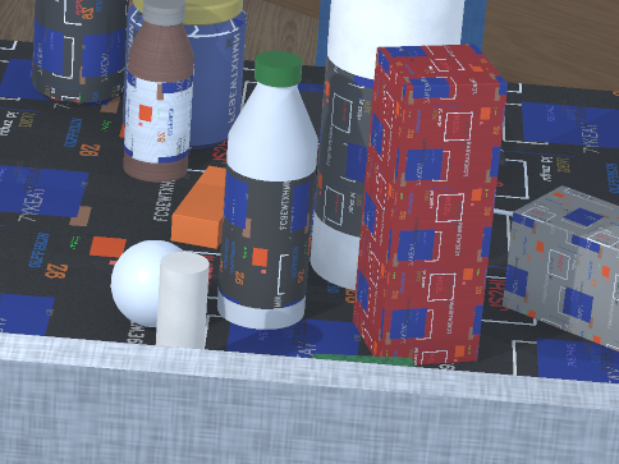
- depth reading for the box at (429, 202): 181 centimetres
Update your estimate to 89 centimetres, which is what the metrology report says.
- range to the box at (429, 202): 89 centimetres
